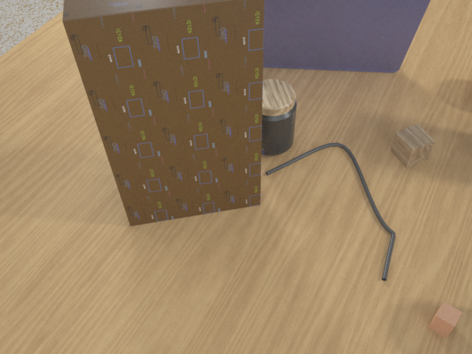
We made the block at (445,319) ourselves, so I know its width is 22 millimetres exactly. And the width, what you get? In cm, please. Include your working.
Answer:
Physical span: about 2.2 cm (as stated)
So the width is 2.2 cm.
